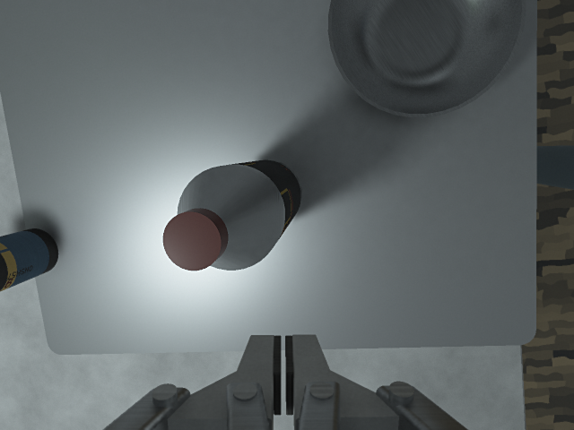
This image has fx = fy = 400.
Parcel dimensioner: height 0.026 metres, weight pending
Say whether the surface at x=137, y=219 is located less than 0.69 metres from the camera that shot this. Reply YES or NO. YES
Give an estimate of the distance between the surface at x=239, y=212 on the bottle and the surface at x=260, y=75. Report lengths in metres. 0.22
